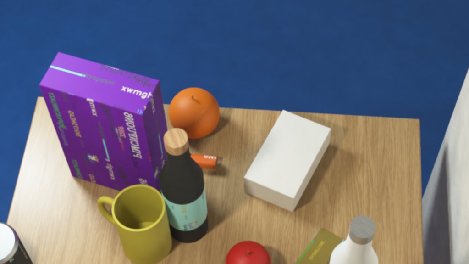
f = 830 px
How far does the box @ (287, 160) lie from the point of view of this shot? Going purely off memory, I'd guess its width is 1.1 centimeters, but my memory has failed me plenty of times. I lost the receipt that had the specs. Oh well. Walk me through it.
Physical size ≈ 8.6 cm
Endpoints: (262, 146), (312, 173)
Apparent size = √((312 - 262)² + (173 - 146)²) = 57 px
Depth = focal length · physical size / apparent size = 830 · 8.6 / 57 = 125.2 cm
